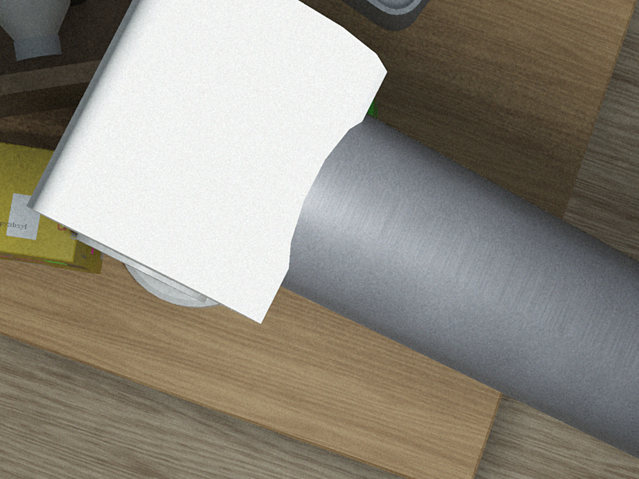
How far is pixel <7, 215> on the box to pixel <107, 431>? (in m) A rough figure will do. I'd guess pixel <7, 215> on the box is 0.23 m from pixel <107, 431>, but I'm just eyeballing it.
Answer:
Roughly 0.78 m
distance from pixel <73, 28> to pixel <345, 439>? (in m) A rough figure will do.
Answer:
Roughly 0.34 m
